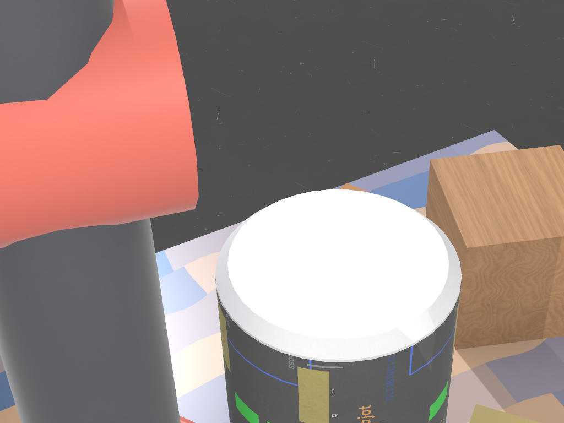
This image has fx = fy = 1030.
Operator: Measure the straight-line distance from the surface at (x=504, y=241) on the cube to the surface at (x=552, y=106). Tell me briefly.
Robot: approx 1726mm
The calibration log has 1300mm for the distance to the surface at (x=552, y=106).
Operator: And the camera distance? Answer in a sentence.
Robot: It's 1300mm.
